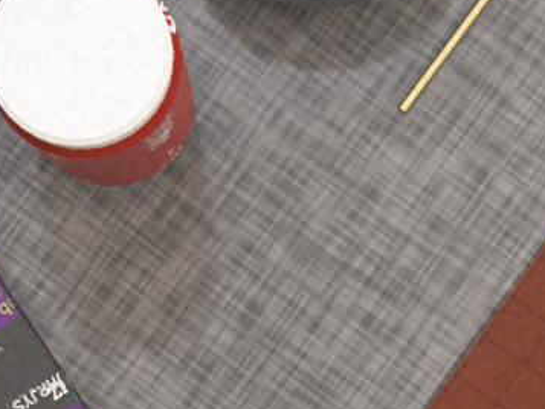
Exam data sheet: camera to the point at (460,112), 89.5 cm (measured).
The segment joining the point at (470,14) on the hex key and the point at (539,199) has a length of 10.4 cm.
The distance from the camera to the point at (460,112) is 89.5 cm.
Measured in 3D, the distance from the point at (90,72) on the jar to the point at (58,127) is 2.6 cm.
